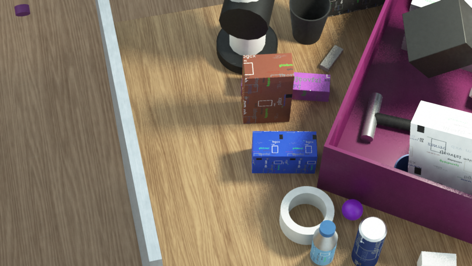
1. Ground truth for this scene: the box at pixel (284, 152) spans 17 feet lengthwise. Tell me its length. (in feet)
About 0.4 feet, going by the photo. Is 17 feet a typo?
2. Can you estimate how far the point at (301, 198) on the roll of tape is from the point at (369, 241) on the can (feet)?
It comes to 0.7 feet.
